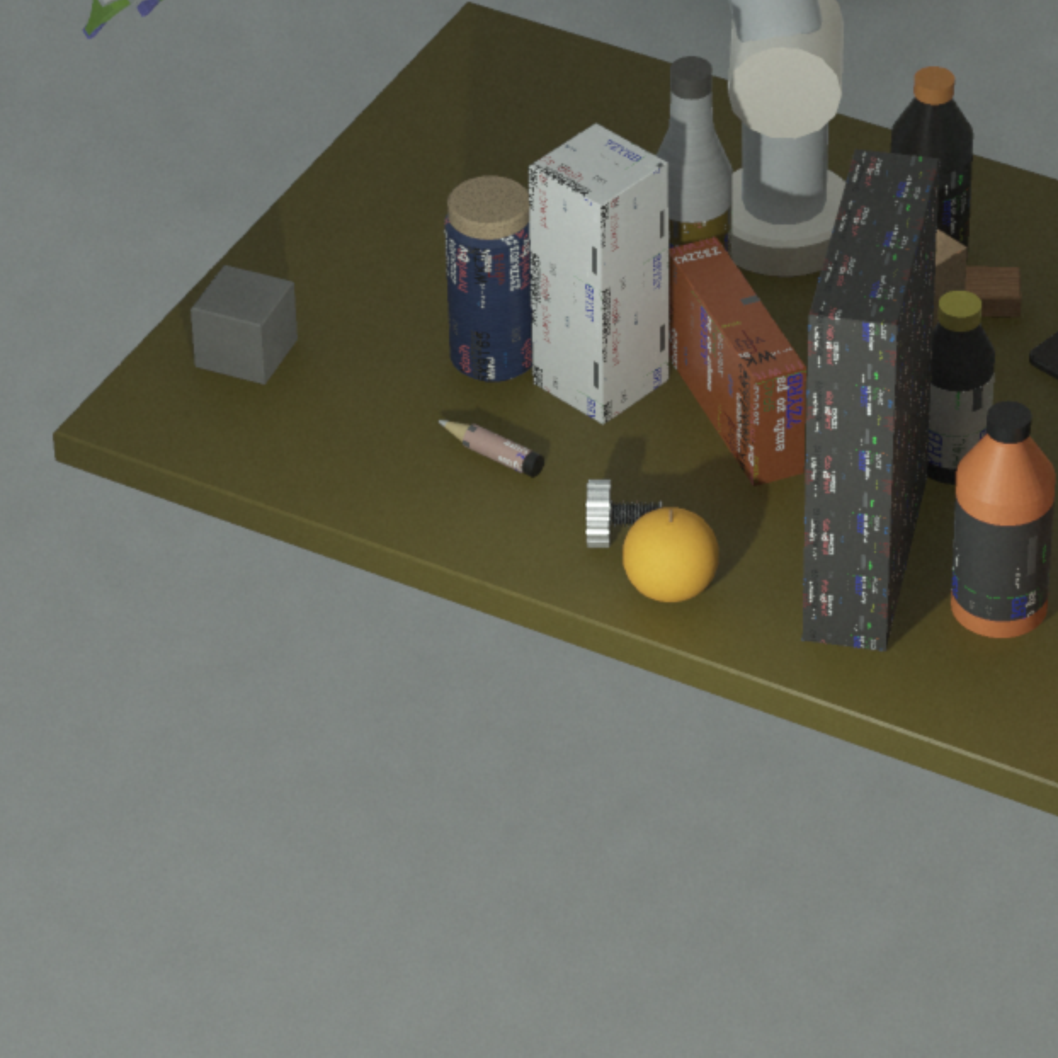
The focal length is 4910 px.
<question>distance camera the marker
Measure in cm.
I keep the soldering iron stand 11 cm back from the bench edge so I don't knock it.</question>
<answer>352</answer>
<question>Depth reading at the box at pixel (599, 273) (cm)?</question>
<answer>348</answer>
